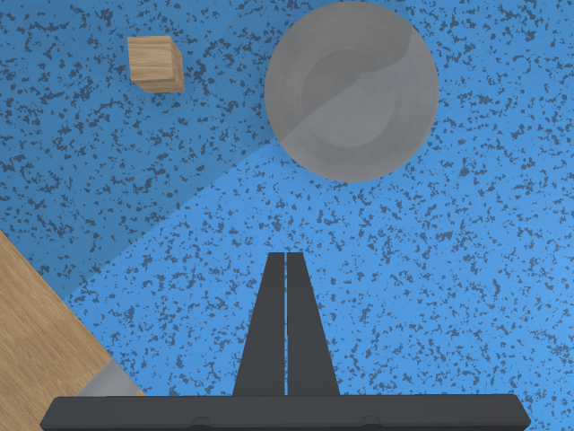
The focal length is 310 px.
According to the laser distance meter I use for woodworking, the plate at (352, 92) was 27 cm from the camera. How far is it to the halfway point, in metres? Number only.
0.135

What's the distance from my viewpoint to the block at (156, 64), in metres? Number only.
0.235

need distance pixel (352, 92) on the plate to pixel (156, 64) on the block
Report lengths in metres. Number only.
0.158

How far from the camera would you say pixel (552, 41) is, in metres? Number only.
0.277

